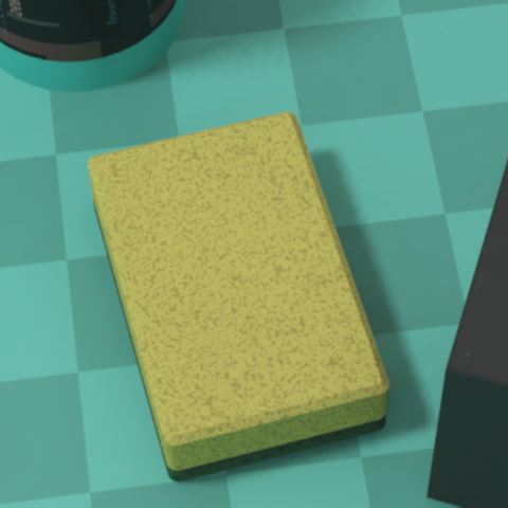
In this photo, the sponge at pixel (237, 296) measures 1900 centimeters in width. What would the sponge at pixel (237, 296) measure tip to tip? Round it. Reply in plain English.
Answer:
I'd put the sponge at pixel (237, 296) at 9 centimeters.
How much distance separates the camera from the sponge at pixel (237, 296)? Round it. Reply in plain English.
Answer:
I'd say 53 centimeters.
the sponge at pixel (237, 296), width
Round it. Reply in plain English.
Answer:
1900 centimeters can't be right. It looks like about 6 centimeters.
